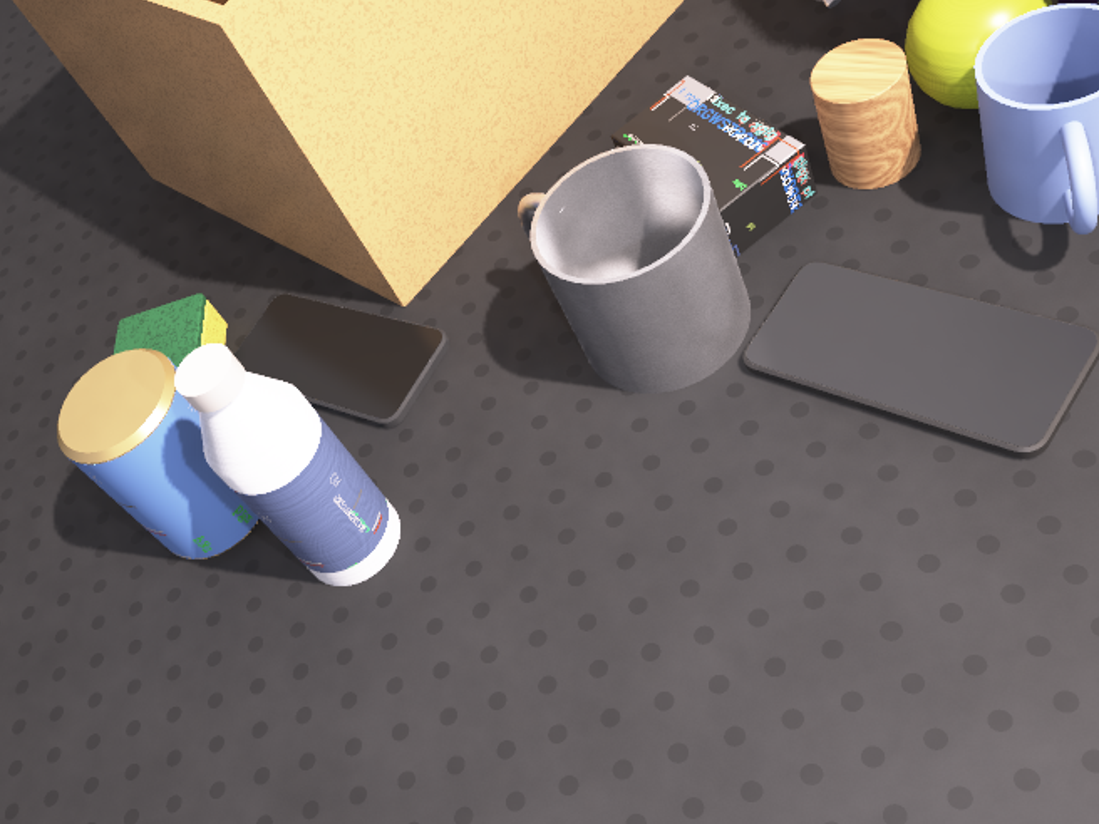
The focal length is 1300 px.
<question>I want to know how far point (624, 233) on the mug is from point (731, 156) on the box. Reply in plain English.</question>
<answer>Straight-line distance, point (624, 233) on the mug to point (731, 156) on the box: 0.069m.</answer>
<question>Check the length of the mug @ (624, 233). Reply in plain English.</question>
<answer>The longest visible dimension of the mug @ (624, 233) is 0.127m.</answer>
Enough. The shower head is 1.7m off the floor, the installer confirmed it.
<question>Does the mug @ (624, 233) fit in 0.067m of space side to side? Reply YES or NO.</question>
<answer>NO.</answer>
